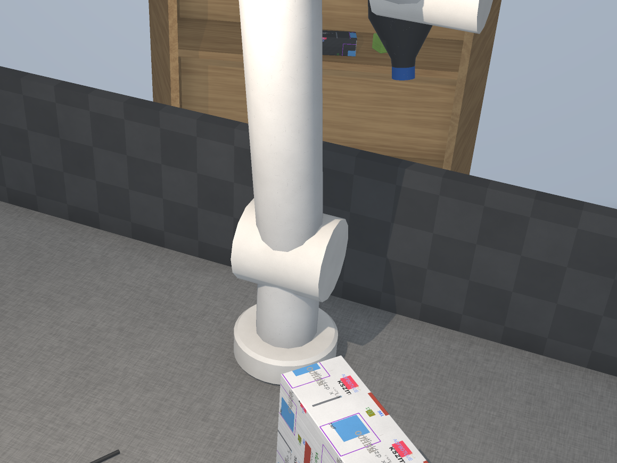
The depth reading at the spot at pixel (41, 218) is 119 cm.
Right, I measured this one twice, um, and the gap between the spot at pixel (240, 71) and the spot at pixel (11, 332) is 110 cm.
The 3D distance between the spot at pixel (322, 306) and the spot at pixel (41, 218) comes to 42.8 cm.
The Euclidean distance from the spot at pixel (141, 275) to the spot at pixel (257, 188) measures 33.3 cm.
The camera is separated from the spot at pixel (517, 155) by 301.8 cm.
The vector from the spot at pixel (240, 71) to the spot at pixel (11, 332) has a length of 110 cm.
